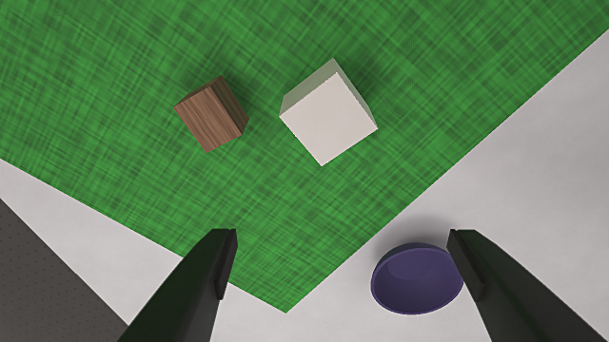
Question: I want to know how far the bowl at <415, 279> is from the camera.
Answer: 37.1cm

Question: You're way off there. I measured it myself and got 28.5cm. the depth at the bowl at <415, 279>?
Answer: 28.5cm

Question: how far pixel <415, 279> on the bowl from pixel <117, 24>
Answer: 27.4cm

